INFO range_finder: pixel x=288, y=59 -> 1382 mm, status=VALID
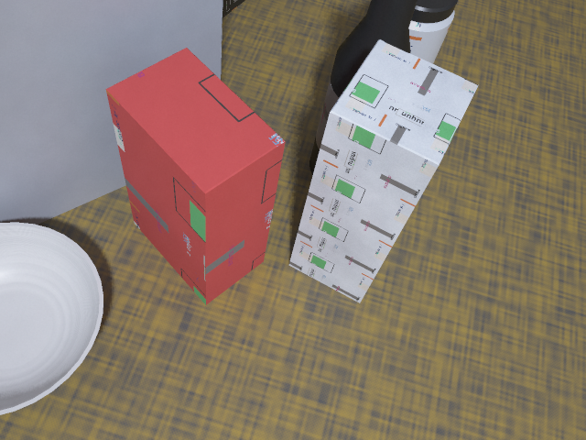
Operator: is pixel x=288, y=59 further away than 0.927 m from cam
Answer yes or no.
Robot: yes
